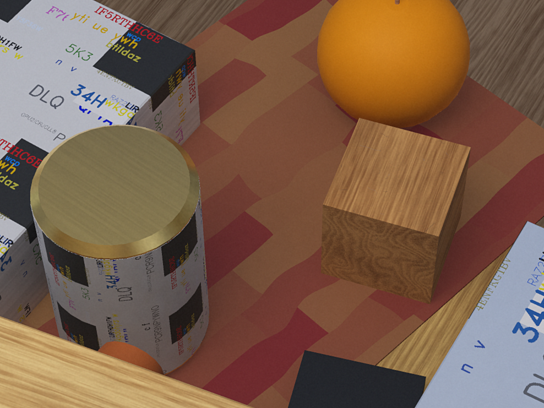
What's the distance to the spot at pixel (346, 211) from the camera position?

73.1 centimeters

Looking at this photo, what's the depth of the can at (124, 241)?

65.5 centimeters

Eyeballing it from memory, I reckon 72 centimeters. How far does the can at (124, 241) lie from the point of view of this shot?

65.5 centimeters

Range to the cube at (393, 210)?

73.1 centimeters

